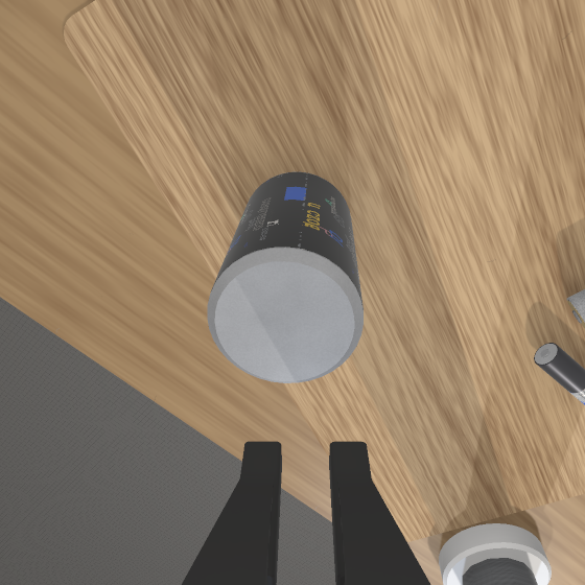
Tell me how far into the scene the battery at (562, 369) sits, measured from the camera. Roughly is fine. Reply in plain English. The battery at (562, 369) sits about 34 cm away.
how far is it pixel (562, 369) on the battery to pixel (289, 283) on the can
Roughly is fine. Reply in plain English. That's roughly 23 cm.
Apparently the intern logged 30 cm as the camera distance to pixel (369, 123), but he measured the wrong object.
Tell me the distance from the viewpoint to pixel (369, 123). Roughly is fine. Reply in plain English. I'd say 29 cm.
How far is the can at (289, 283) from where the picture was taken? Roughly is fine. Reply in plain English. Roughly 21 cm.
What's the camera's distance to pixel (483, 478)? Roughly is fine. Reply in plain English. It's roughly 42 cm from the lens.
